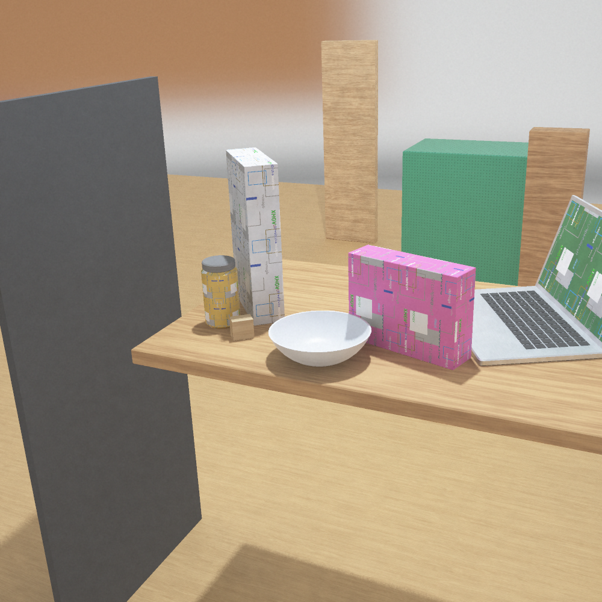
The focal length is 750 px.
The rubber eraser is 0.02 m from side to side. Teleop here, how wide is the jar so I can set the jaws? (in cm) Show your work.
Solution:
Depth ~ 140.7 cm
Opposite edges: (202, 293), (238, 290)
Size in pixels = sqrt((238 - 202)**2 + (293 - 290)**2) = 36 px
Actual size = depth * size in pixels / focal length = 140.7 * 36 / 750 = 6.8 cm
